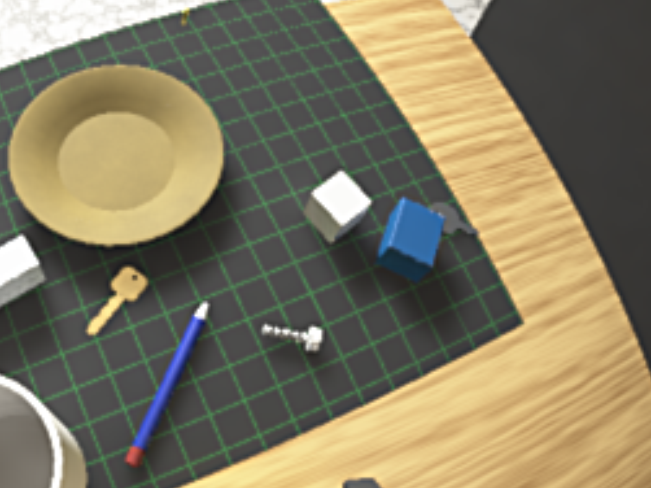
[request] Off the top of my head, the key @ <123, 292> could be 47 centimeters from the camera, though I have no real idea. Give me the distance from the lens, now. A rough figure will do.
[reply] Relative to the camera, the key @ <123, 292> sits at a depth of 40 centimeters.
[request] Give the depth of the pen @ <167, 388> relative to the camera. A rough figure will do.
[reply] The pen @ <167, 388> is at a depth of 38 centimeters.
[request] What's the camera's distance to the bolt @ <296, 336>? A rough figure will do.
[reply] The camera sees the bolt @ <296, 336> at a depth of 42 centimeters.
